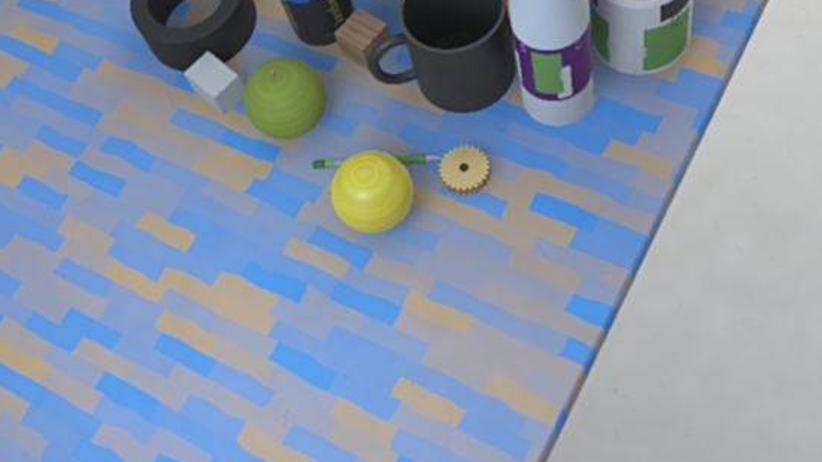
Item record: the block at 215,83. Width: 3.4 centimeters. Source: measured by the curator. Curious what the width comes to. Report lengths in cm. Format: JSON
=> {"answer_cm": 3.4}
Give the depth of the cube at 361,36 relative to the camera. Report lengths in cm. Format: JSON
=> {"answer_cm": 100.1}
